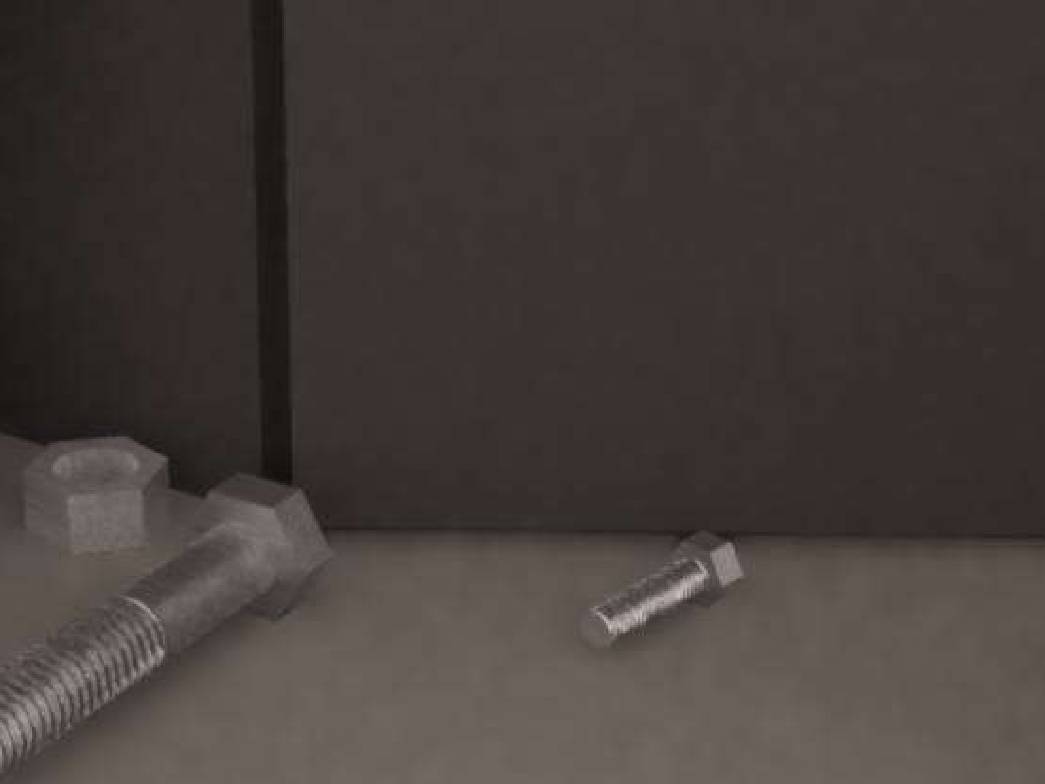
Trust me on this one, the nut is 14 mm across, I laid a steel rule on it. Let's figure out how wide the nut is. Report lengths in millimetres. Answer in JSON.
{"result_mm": 14}
